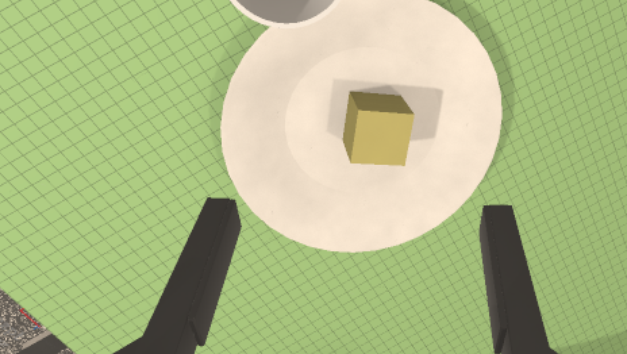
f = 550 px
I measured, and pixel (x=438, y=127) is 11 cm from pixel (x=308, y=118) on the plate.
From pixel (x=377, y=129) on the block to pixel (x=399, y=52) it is 7 cm.
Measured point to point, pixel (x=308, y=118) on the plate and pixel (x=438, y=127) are 11 cm apart.
